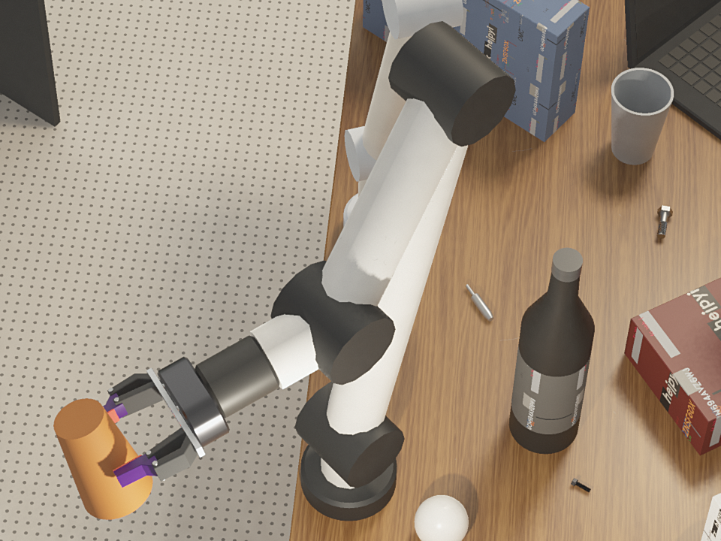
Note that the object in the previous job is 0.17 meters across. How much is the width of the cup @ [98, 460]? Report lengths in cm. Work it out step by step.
Depth ≈ 208.1 cm
Opposite edges: (72, 476), (126, 440)
Size in pixels = √((126 - 72)² + (476 - 440)²) = 65 px
Focal length ≈ 2340 px
True size = depth × size in pixels / focal length = 208.1 × 65 / 2340 = 5.8 cm
